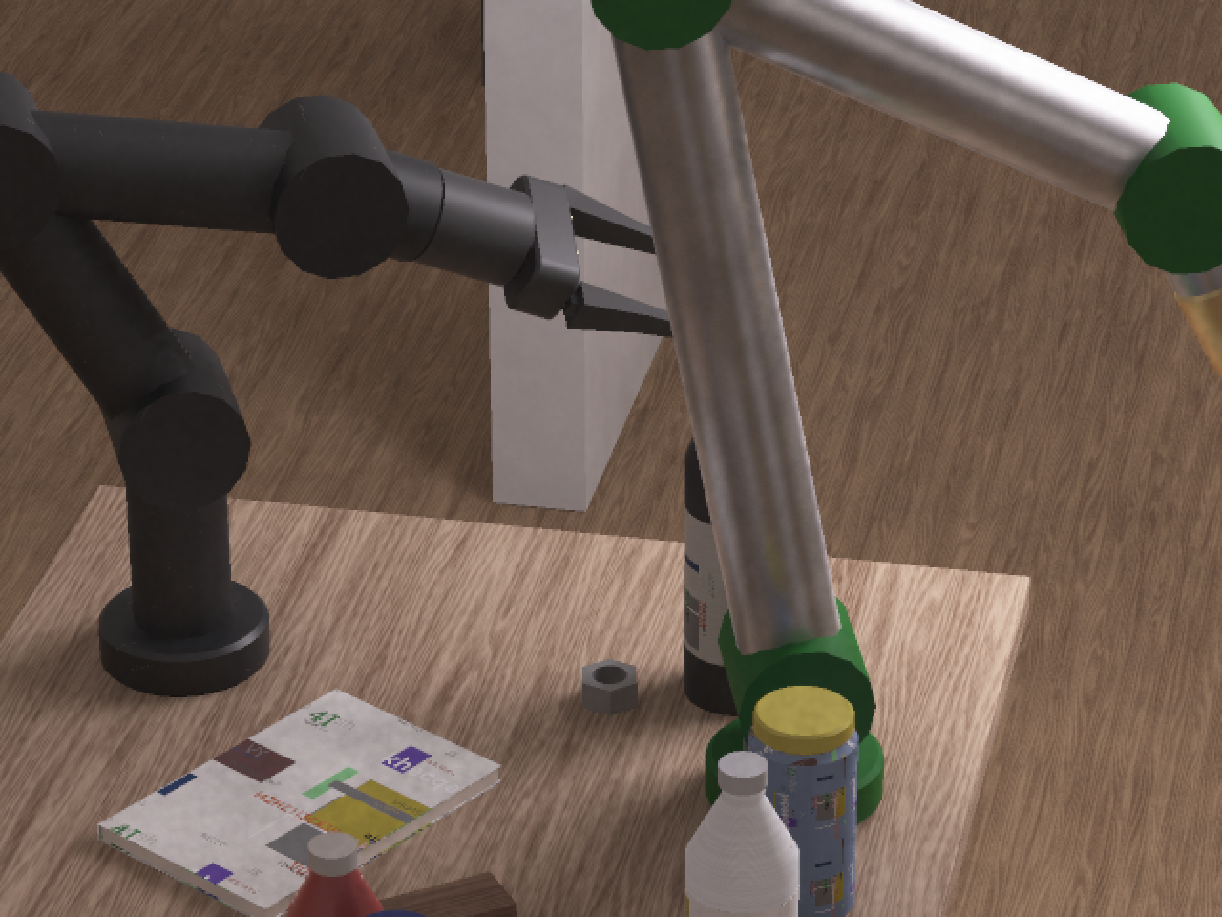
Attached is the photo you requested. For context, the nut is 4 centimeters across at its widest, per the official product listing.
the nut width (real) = 4 centimeters
